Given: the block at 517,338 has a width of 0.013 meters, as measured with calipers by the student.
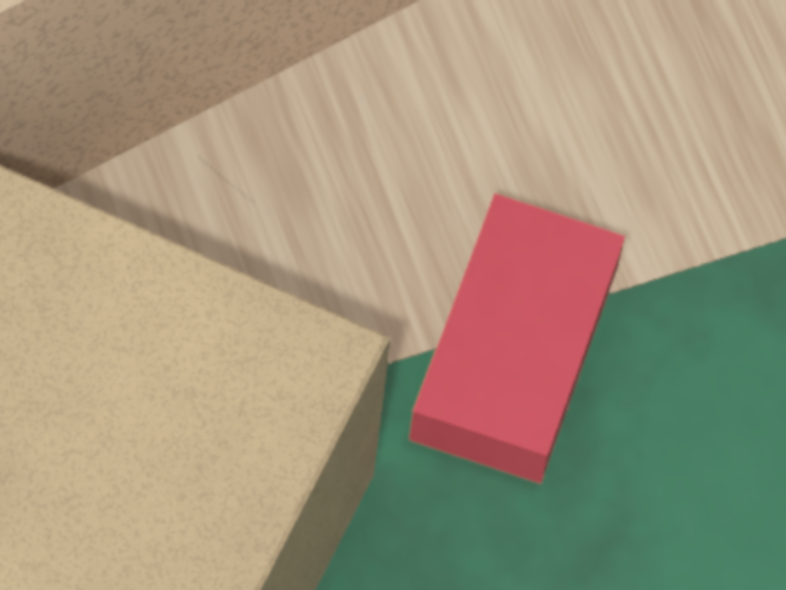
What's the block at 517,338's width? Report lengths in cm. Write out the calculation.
Real size ≈ 1.3 cm (given)
So the width is 1.3 cm.
